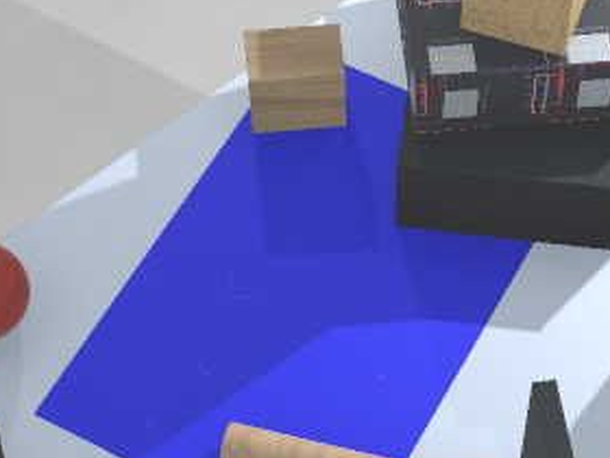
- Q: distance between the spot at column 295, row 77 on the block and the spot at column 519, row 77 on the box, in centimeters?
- Roughly 15.1 cm.
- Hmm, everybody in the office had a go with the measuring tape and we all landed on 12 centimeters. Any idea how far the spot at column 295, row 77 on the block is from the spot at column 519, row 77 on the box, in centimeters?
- 12 cm, as you mentioned.
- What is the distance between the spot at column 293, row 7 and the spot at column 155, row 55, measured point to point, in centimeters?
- It comes to 14.2 cm.
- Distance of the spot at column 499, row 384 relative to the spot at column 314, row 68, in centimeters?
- 17.9 cm
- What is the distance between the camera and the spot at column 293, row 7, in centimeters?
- 183.1 cm.
